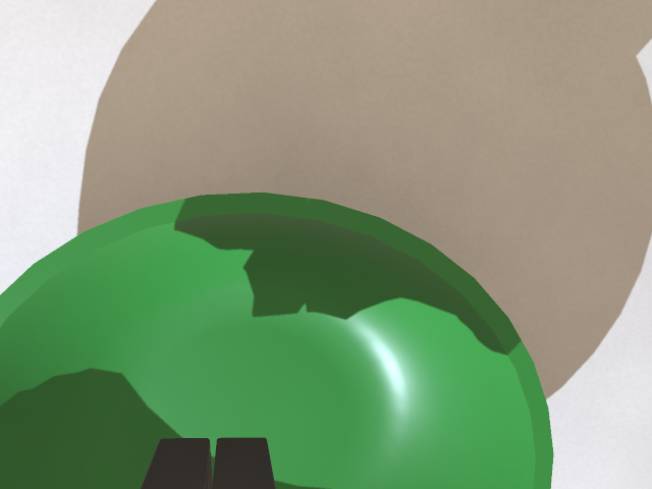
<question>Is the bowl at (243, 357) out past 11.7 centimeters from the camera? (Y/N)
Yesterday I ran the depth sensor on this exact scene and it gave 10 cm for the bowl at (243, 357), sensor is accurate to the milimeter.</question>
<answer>N</answer>
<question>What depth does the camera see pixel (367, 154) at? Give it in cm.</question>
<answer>9.7 centimeters</answer>
